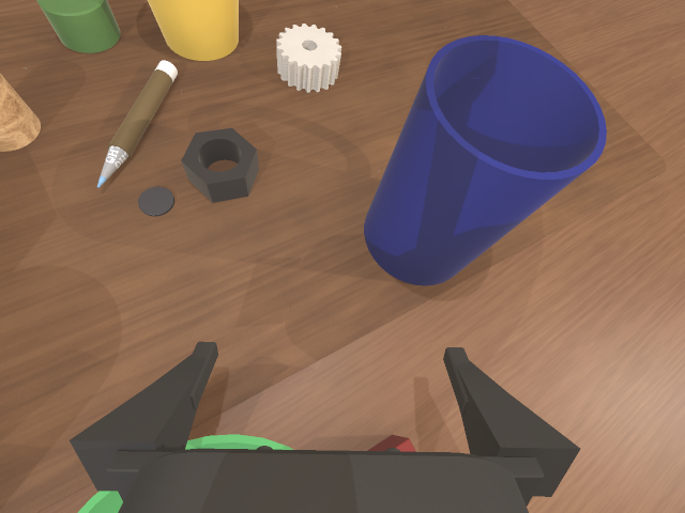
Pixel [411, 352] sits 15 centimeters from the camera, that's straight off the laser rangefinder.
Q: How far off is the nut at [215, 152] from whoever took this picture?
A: roughly 16.6 centimeters
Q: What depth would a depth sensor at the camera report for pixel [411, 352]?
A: 15 centimeters
